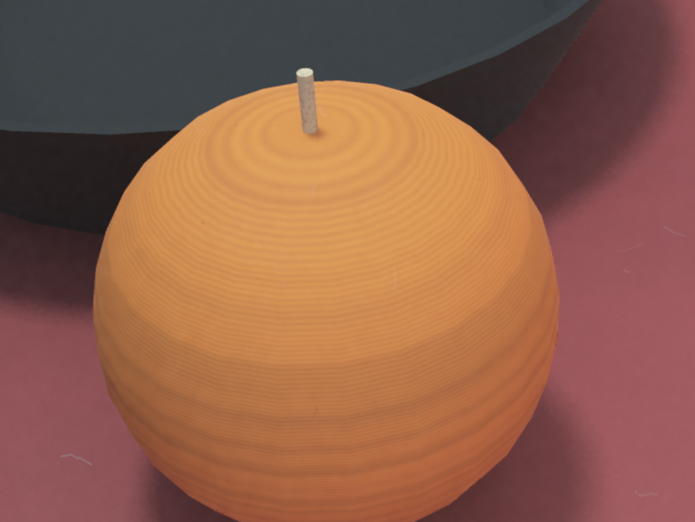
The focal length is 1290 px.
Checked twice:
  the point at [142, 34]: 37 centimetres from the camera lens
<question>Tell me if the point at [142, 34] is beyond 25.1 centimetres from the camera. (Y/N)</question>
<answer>Y</answer>
